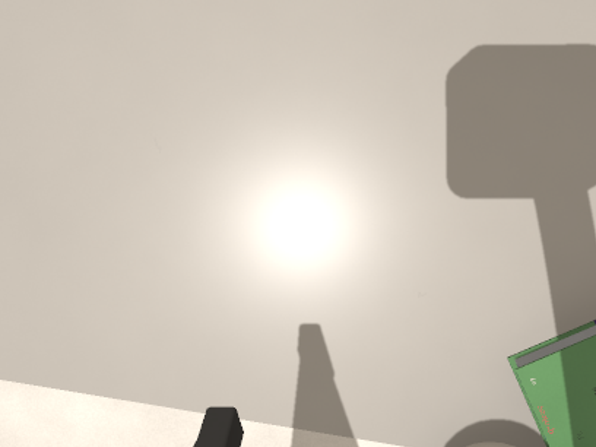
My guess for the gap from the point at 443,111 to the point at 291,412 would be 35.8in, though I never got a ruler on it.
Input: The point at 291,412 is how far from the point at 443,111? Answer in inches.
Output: 4.7in
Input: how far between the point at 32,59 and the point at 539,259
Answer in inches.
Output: 7.4in
